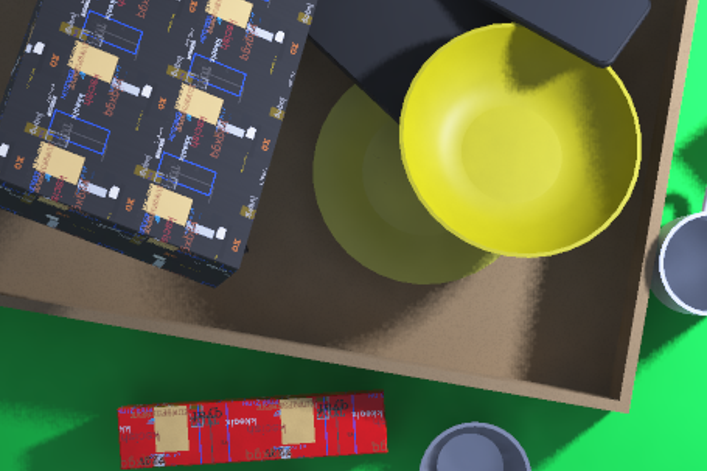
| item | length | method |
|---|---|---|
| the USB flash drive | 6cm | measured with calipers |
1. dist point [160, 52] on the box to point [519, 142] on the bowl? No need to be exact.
It comes to 29cm.
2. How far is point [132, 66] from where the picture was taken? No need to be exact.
Around 131cm.
